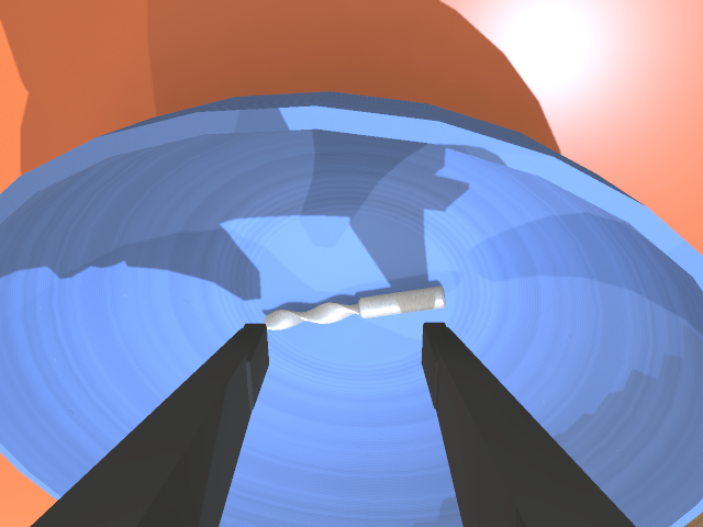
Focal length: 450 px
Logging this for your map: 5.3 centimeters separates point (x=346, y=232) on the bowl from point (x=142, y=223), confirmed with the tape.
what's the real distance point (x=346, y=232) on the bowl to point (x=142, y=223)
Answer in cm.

5.3

